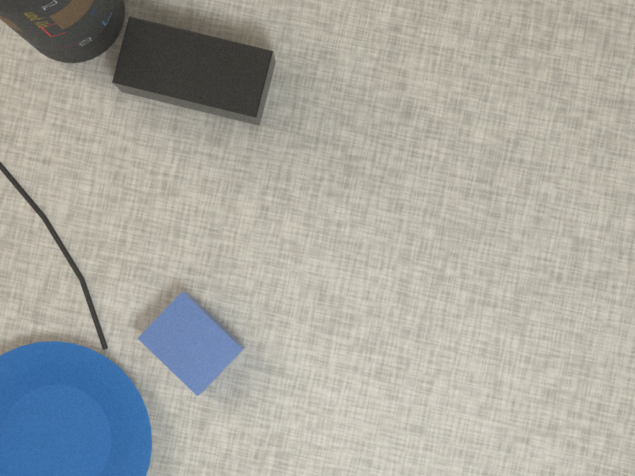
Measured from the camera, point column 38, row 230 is 84 cm away.
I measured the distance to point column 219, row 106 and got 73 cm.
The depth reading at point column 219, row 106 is 73 cm.
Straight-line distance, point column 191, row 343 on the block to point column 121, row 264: 7.5 cm.
